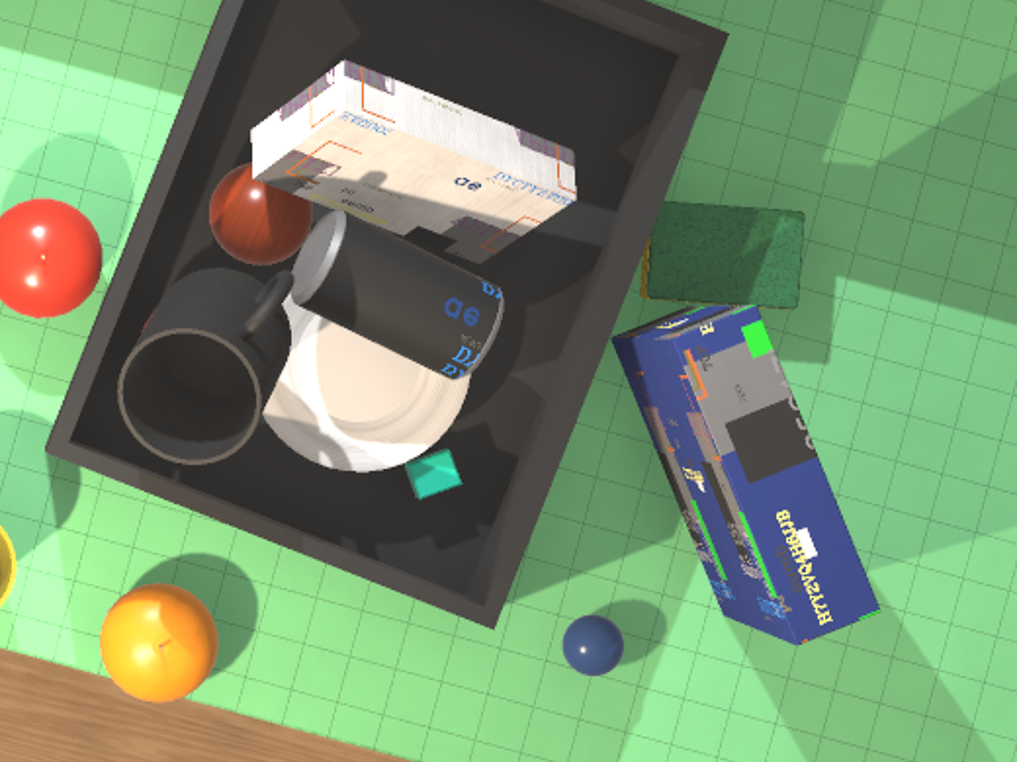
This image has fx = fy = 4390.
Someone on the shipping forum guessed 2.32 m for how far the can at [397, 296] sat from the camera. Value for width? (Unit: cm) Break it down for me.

Depth ~ 274.1 cm
Endpoints: (374, 340), (419, 249)
Span in pixels = sqrt((419 - 374)**2 + (340 - 249)**2) = 102 px
True span = depth * span in pixels / focal length = 274.1 * 102 / 4390 = 6.4 cm
